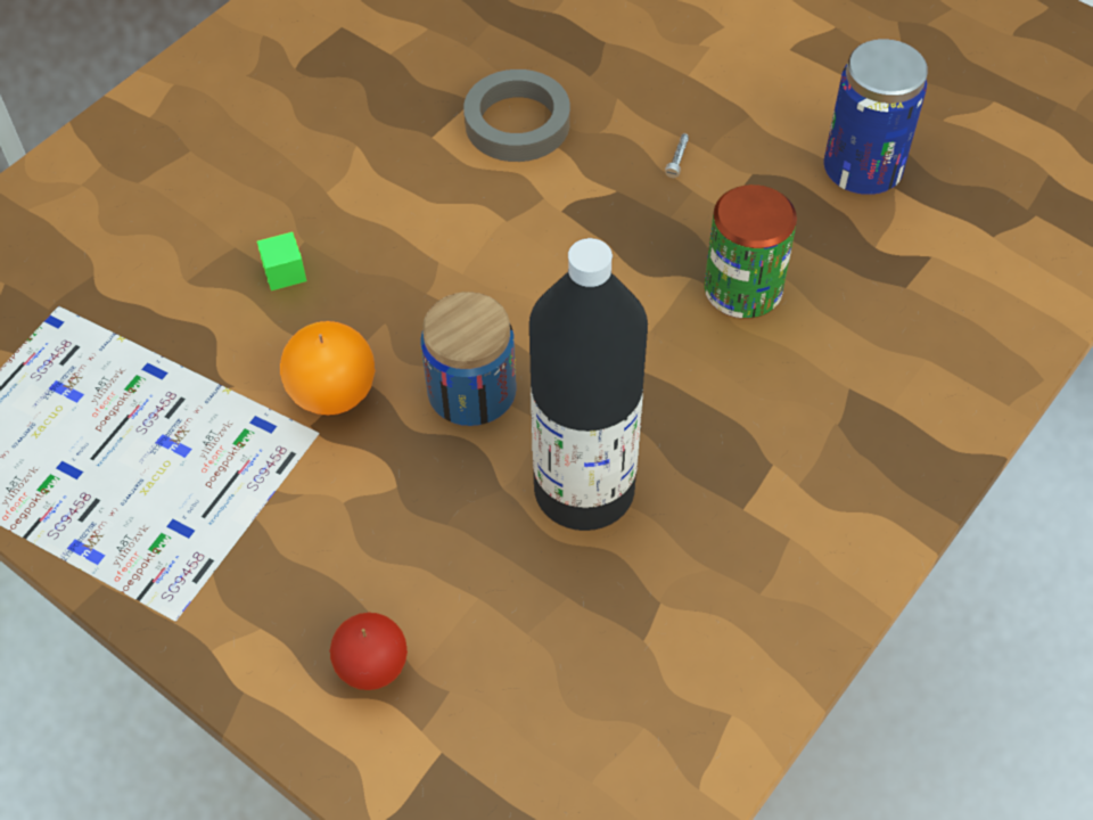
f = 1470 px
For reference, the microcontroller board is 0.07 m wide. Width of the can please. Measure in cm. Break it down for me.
Depth ~ 131.8 cm
Endpoints: (709, 244), (788, 259)
Size in the image = sqrt((788 - 709)**2 + (259 - 244)**2) = 80 px
Actual size = depth * size in the image / focal length = 131.8 * 80 / 1470 = 7.2 cm
